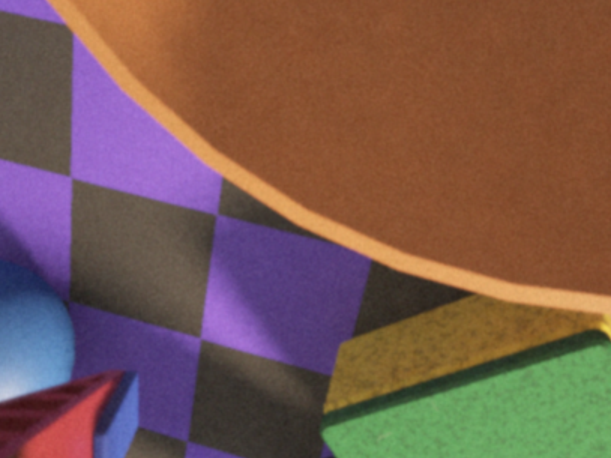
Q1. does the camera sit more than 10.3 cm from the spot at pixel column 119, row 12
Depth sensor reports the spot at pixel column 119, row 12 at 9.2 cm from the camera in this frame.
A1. No.

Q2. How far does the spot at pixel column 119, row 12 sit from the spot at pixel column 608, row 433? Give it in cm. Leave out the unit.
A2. 11.9

